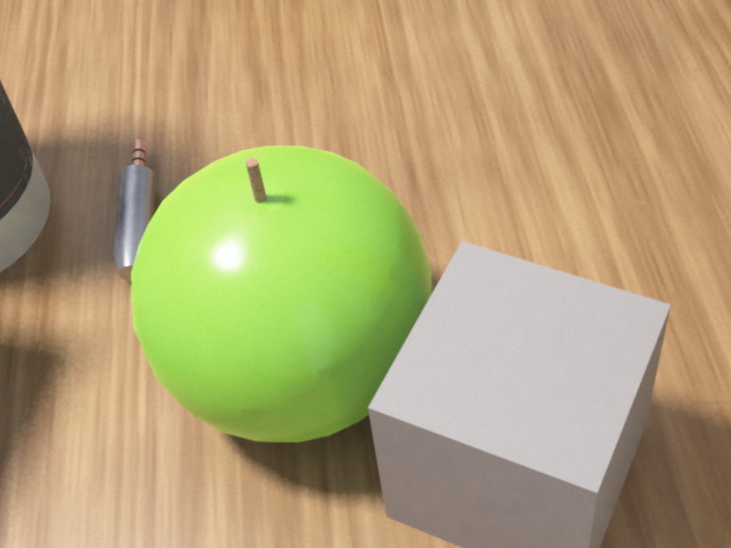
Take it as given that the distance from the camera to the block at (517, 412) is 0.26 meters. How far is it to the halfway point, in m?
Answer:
0.13 meters
